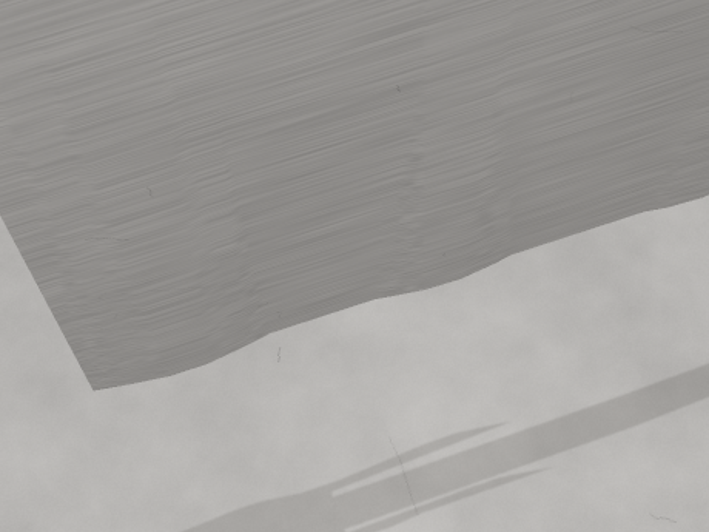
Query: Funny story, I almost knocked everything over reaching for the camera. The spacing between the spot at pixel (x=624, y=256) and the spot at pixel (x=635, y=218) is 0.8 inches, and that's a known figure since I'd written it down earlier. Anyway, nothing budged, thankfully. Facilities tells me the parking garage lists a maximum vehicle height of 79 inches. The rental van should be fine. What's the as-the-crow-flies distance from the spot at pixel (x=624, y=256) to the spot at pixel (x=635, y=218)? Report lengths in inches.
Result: 0.8 inches
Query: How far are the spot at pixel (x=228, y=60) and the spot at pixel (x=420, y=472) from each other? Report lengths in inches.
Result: 14.4 inches
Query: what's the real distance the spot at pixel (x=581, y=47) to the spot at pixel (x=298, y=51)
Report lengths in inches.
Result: 2.9 inches
